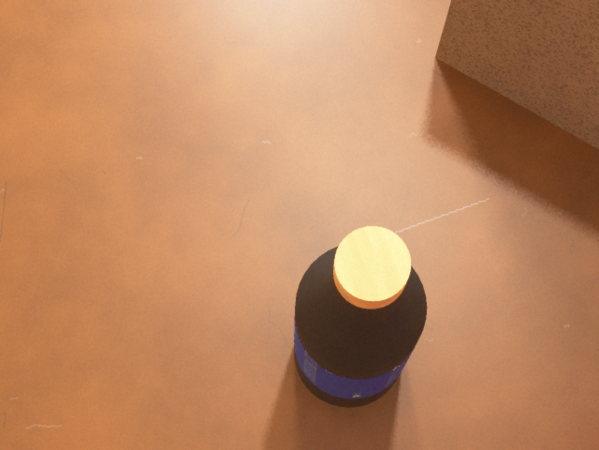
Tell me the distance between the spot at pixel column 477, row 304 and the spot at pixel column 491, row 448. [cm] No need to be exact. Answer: I get 8 centimeters.
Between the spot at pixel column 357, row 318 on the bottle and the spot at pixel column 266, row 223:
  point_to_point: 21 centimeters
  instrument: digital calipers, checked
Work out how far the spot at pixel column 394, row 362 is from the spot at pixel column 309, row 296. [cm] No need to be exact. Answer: I get 5 centimeters.
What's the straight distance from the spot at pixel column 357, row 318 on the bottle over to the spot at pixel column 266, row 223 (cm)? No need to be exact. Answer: It's 21 centimeters.
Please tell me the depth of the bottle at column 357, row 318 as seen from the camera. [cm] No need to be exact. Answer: The camera is 59 centimeters from the bottle at column 357, row 318.
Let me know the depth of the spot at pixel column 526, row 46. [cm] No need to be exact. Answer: That's 73 centimeters.
